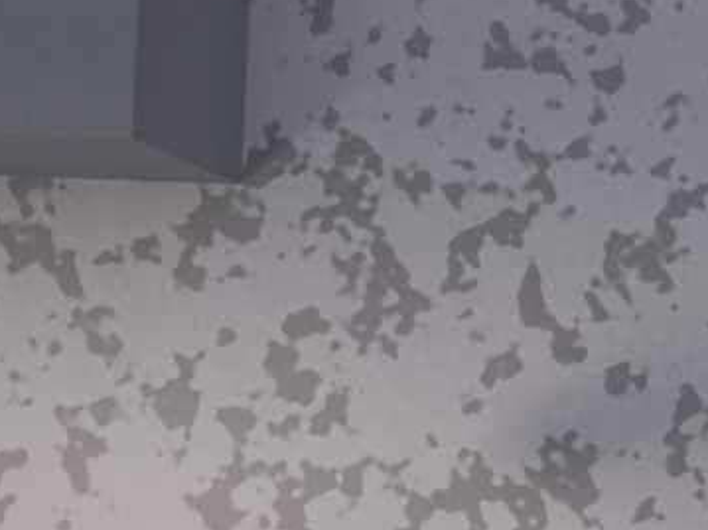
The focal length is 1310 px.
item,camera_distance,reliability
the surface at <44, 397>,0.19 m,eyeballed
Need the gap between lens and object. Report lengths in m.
0.239
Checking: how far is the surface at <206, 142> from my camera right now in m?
0.213
